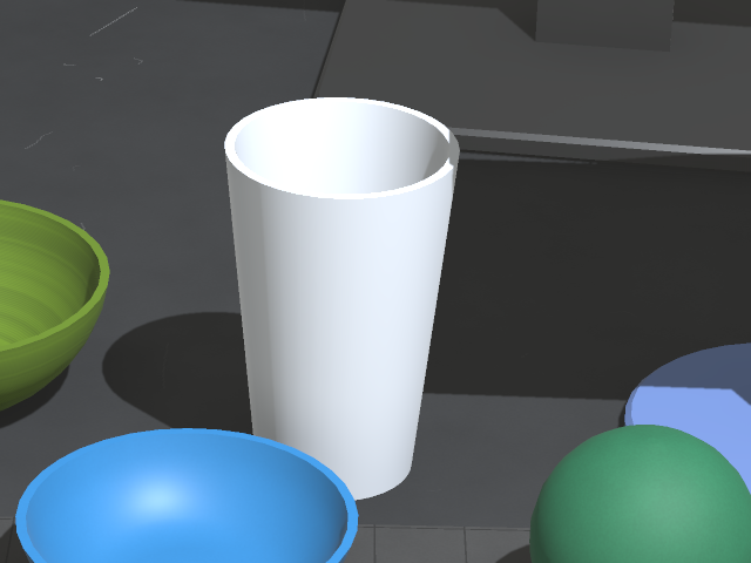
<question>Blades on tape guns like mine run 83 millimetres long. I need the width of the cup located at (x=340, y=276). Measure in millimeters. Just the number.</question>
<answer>61</answer>
